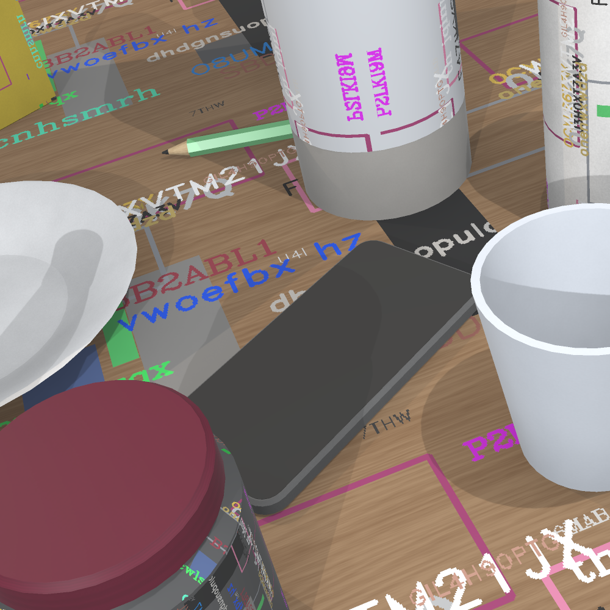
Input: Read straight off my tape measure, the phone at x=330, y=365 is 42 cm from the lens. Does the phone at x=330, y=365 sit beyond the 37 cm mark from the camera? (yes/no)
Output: yes
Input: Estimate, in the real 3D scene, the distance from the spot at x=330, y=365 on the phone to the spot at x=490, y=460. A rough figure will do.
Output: 8 cm
